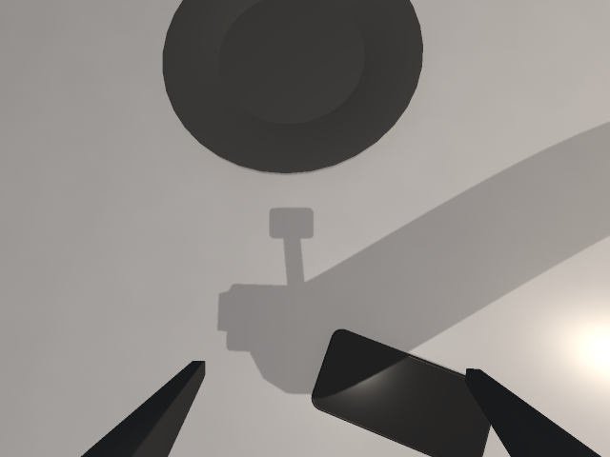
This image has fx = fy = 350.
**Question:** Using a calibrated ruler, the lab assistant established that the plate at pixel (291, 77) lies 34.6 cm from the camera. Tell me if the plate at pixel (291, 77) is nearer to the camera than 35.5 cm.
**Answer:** yes

